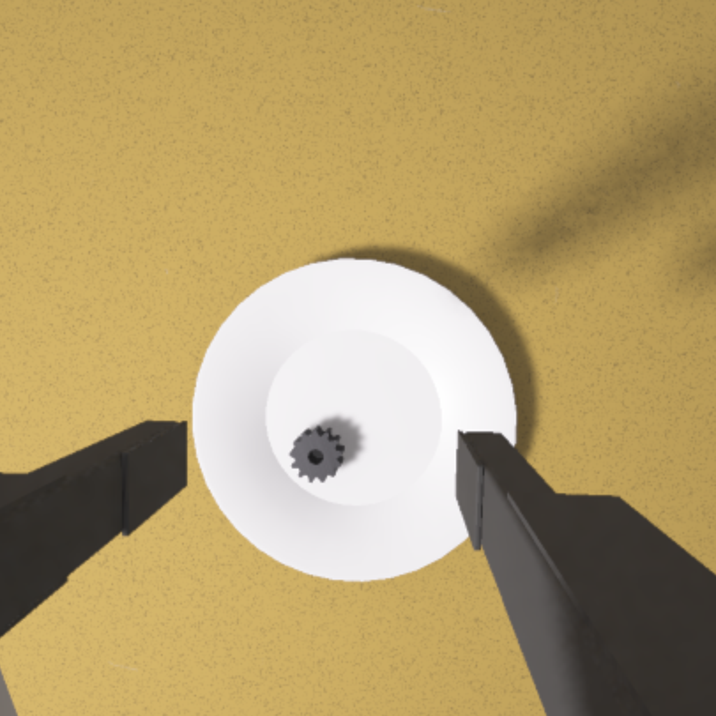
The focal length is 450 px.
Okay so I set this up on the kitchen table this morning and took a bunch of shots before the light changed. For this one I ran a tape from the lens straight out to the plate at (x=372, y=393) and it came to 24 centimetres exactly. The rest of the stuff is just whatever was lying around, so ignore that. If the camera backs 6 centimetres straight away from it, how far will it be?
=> 30 centimetres.
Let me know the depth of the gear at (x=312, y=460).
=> About 24 centimetres.
